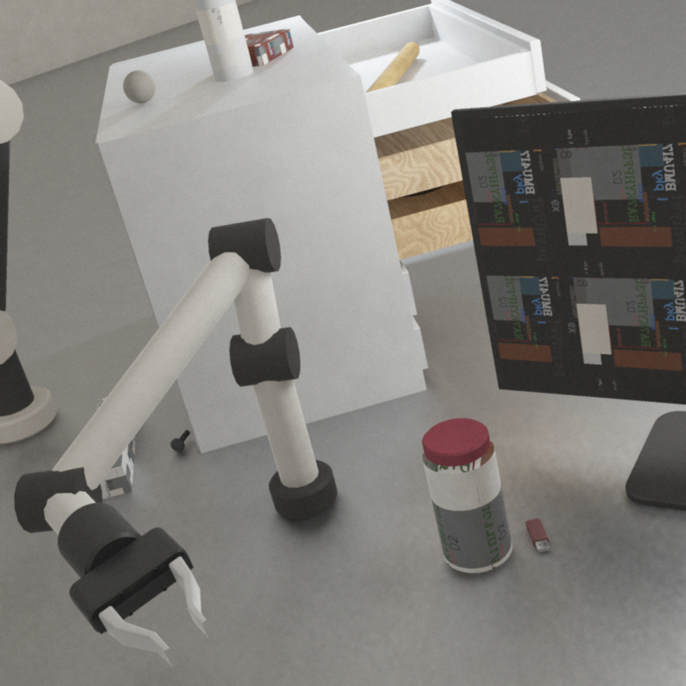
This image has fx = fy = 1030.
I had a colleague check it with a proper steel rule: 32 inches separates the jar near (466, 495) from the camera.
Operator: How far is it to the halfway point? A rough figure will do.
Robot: 16 inches
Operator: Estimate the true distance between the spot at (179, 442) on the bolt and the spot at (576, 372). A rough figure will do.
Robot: About 17 inches
